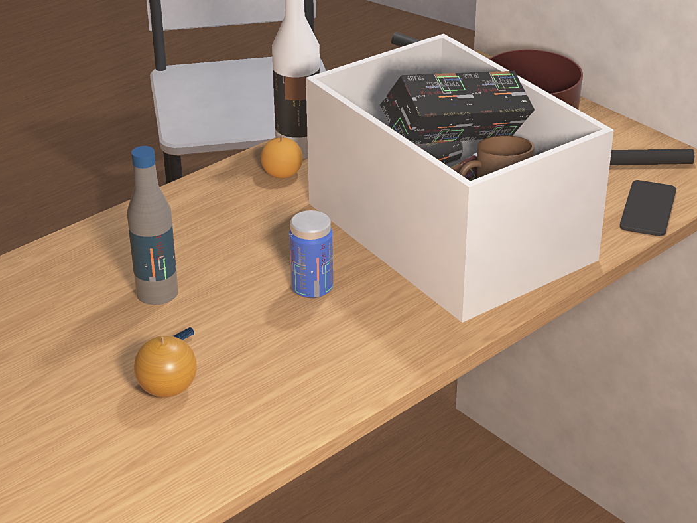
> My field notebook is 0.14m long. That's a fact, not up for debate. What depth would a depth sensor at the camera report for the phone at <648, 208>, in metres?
2.15m
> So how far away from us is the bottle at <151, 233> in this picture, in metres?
1.9m
